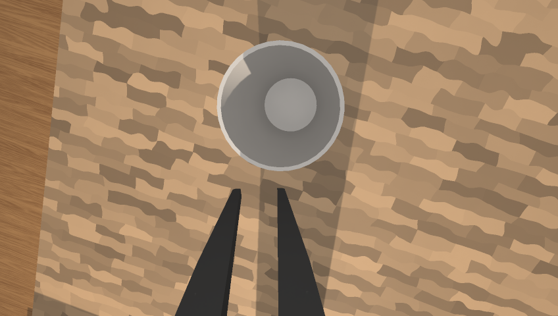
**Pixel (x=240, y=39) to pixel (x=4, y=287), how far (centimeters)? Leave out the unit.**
214.1

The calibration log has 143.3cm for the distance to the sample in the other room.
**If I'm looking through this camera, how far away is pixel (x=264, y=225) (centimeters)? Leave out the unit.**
33.3

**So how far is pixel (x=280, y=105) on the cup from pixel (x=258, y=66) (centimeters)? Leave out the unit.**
8.4

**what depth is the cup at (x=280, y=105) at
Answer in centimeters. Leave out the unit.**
29.4

